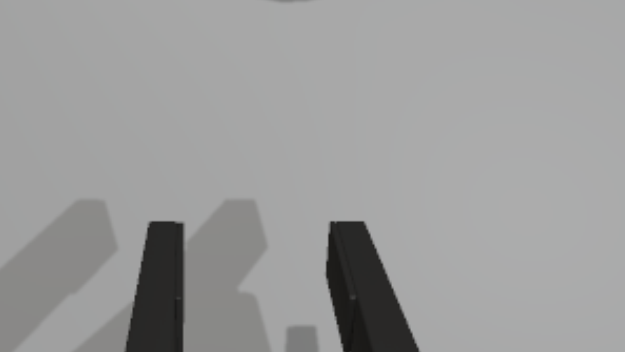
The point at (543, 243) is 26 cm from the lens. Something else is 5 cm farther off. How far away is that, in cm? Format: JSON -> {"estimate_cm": 31}
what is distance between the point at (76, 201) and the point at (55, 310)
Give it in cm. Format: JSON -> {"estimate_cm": 3.3}
